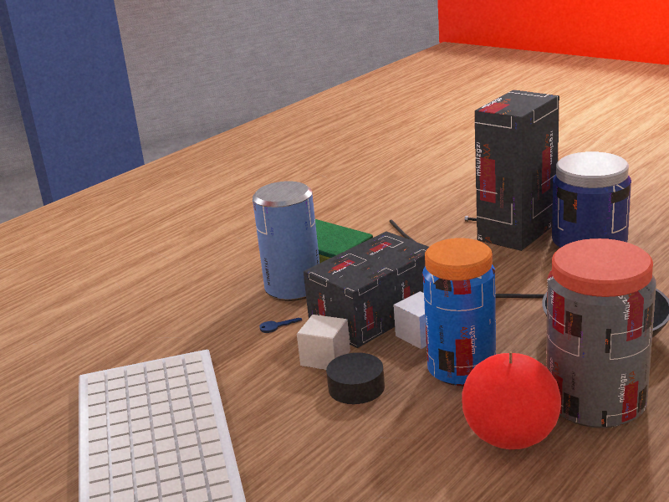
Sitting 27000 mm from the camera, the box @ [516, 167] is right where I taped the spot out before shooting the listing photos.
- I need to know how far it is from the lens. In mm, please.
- That 27000 mm doesn't fit this picture. I'd estimate 1064 mm.
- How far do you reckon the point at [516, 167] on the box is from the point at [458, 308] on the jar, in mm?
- approx 298 mm
